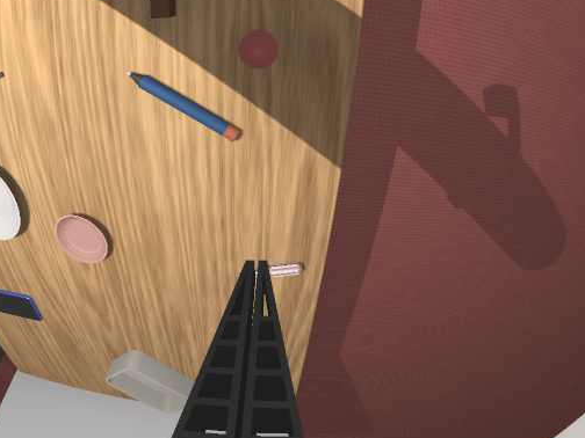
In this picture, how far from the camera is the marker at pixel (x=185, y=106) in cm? 36
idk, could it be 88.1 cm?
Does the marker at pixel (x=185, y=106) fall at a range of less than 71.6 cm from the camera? yes
